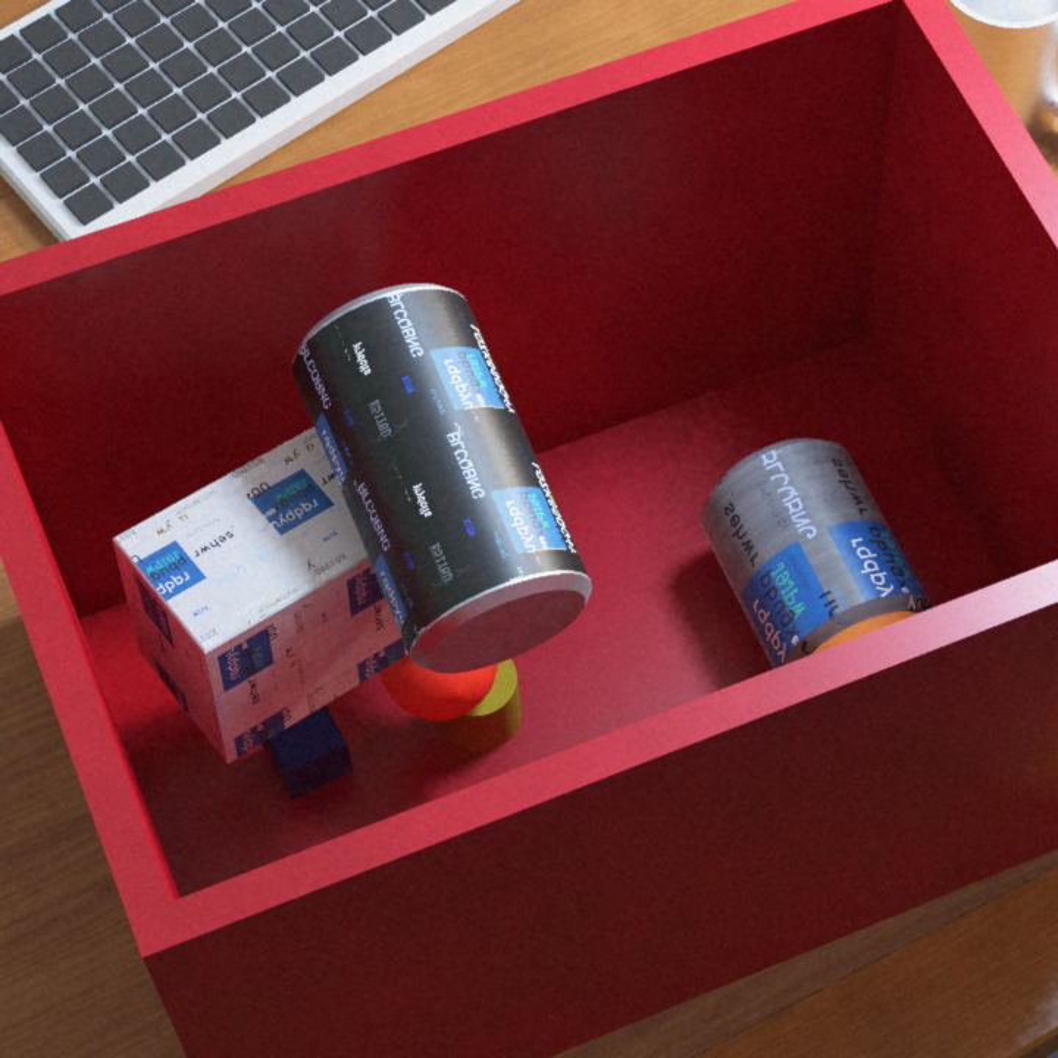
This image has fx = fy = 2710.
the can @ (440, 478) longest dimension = 13.3 cm.
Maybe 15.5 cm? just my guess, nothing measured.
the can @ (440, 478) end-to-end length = 13.3 cm.
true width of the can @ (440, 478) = 6.4 cm.
